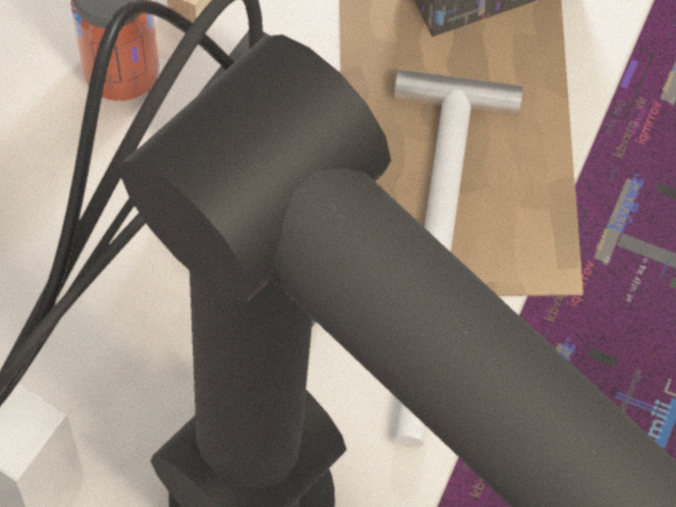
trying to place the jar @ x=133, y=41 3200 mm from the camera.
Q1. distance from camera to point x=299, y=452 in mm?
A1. 1639 millimeters

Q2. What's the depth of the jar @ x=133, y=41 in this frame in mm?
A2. 1859 millimeters

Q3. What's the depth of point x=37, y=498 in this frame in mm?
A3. 1708 millimeters

